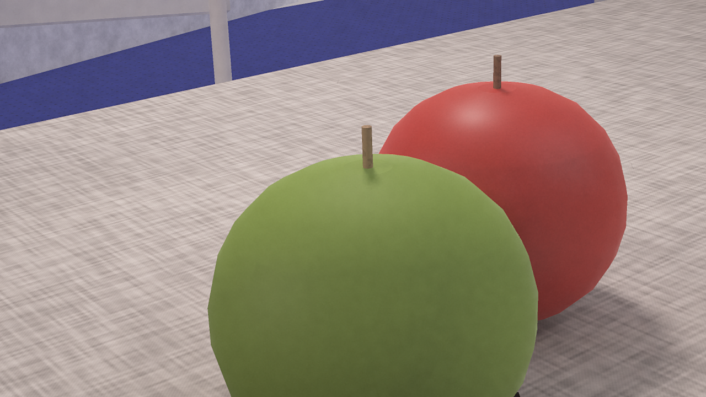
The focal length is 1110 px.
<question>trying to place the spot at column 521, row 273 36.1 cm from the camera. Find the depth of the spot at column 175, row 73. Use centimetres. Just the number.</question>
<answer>434.5</answer>
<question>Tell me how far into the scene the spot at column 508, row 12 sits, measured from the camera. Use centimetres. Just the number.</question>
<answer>523.4</answer>
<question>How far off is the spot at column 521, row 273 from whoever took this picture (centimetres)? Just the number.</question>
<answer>26.2</answer>
